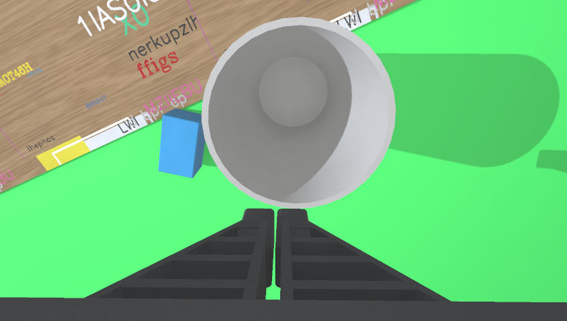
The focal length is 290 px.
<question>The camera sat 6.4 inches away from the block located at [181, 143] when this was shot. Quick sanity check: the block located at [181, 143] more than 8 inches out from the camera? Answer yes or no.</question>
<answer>No</answer>
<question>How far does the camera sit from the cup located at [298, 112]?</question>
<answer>Roughly 6.8 inches</answer>
